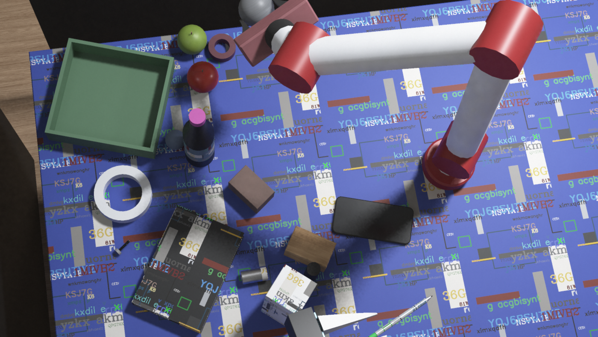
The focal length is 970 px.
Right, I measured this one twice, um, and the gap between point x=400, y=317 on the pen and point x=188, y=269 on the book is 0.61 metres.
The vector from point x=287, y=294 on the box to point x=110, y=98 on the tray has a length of 0.77 metres.
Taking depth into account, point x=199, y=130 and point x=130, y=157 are 0.31 metres apart.
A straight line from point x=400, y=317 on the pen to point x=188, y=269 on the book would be 0.61 metres long.
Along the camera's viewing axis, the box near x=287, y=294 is 2.23 metres out.
